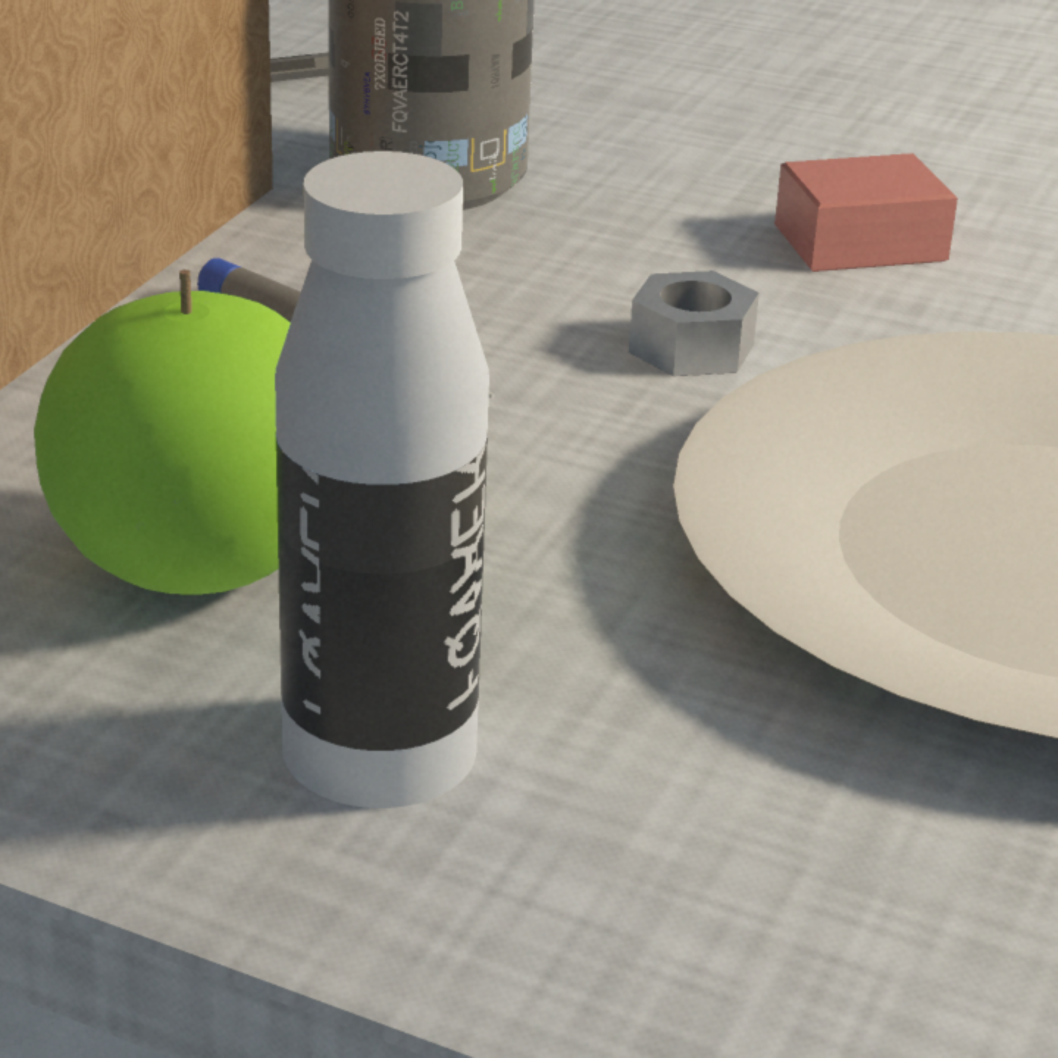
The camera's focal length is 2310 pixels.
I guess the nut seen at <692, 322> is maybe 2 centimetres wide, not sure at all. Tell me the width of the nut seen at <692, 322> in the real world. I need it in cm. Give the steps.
Distance ~ 65.3 cm
Endpoints: (630, 318), (753, 327)
Size in pixels = sqrt((753 - 630)**2 + (327 - 318)**2) = 123 px
Physical size = distance * size in pixels / focal length = 65.3 * 123 / 2310 = 3.5 cm
